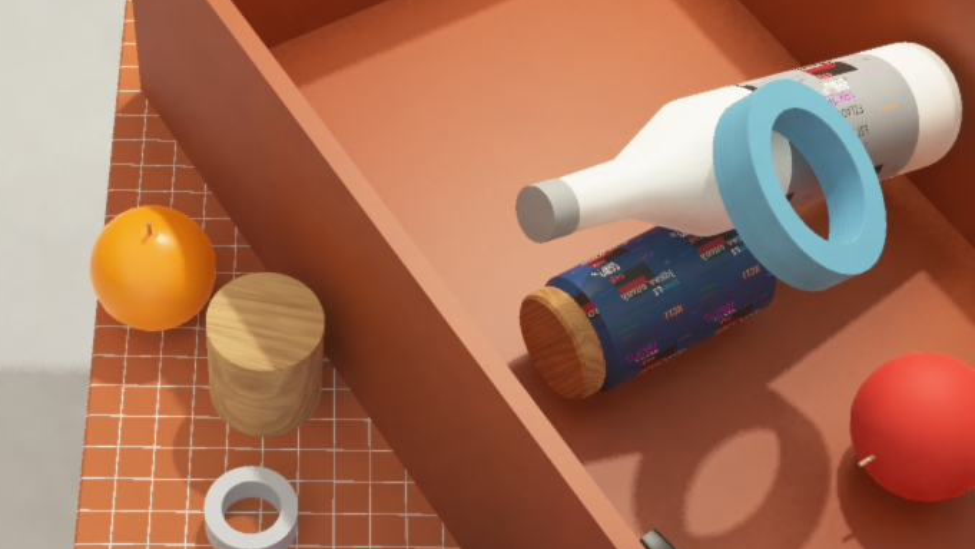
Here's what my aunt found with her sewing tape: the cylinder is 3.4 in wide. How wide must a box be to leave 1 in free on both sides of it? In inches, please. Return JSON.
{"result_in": 5.4}
